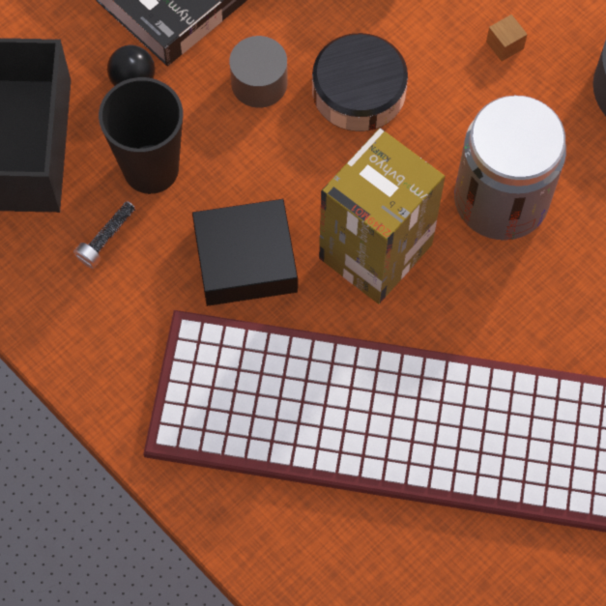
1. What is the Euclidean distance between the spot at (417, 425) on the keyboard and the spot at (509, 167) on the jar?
Around 0.7 ft.
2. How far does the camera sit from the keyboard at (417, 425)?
Around 4.3 ft.
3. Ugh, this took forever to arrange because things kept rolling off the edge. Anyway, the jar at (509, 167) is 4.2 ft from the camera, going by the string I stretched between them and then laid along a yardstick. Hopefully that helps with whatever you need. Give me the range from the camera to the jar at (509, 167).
4.2 ft.
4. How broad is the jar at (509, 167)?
Around 0.3 ft.
